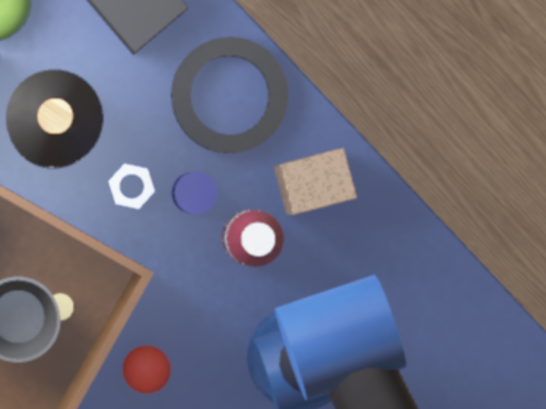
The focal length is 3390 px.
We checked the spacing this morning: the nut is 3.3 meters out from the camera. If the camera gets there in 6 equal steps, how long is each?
0.55 meters.

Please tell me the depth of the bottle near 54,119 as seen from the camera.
Roughly 3.01 meters.

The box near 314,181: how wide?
Roughly 0.07 meters.

